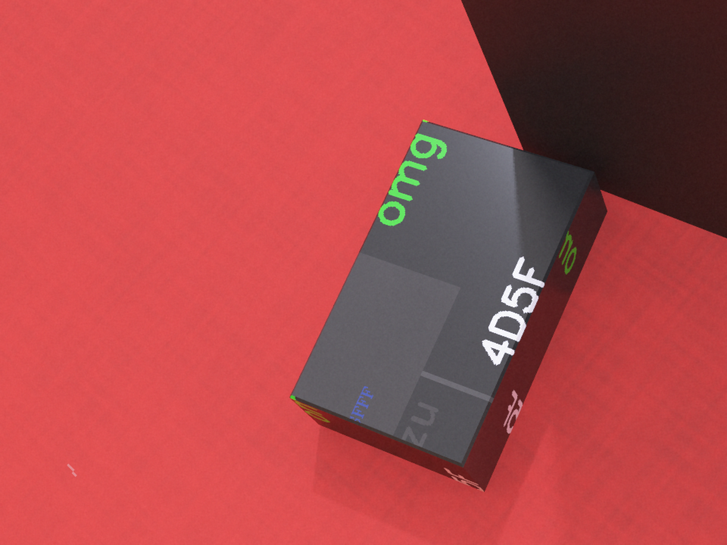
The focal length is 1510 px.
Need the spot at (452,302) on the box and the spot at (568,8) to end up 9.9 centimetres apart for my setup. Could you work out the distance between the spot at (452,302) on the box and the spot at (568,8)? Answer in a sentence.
I get 10.4 centimetres.

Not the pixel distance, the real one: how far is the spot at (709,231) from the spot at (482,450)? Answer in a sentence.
They're about 9.8 centimetres apart.

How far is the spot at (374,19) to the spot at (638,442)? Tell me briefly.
Around 17.5 centimetres, point to point.

